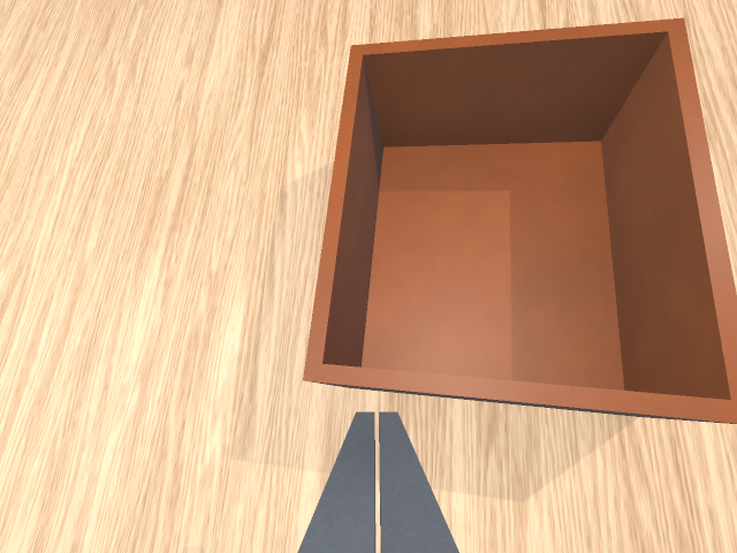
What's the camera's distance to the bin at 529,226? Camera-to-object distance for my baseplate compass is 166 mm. 223 mm.
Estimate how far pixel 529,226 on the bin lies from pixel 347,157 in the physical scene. 117 mm.
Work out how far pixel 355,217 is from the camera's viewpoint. 187 mm.
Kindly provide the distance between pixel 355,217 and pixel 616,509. 183 mm.
